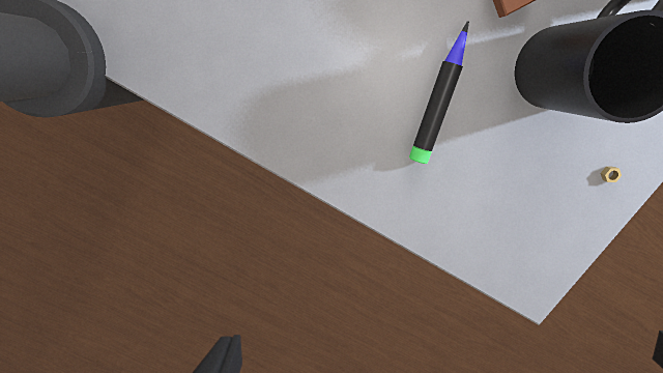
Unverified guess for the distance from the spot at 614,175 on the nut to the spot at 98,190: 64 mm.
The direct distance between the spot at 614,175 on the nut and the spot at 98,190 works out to 1221 mm.
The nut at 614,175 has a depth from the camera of 357 mm.
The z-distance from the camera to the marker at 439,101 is 323 mm.
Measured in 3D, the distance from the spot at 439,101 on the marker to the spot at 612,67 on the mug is 130 mm.
